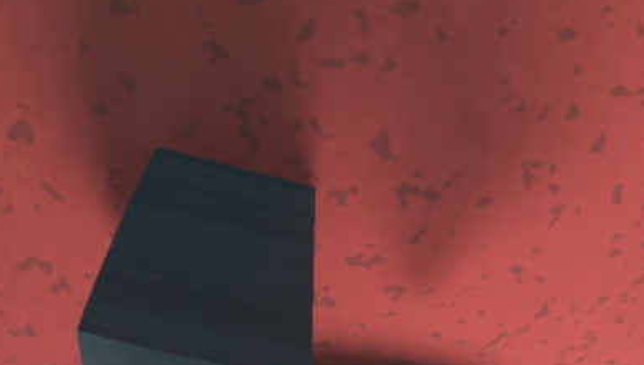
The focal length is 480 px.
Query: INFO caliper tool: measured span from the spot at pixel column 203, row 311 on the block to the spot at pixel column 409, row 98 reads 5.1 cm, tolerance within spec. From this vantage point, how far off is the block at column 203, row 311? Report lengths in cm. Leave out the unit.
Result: 6.6
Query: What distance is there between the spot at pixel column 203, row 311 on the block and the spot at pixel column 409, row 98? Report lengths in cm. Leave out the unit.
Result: 5.1
